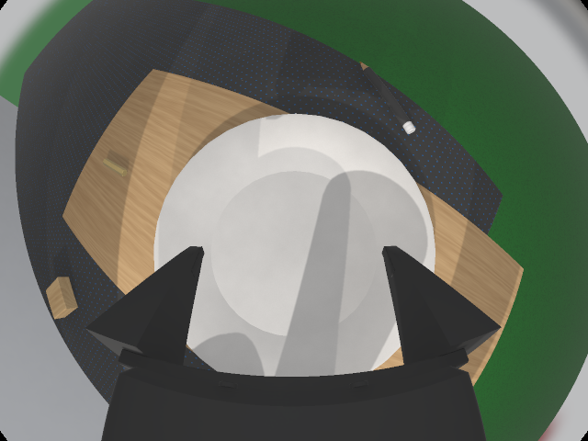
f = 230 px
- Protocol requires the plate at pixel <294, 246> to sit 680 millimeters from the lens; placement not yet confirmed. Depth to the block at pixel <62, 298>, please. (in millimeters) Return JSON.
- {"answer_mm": 156}
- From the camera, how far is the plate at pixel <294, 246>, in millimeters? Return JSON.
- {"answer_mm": 182}
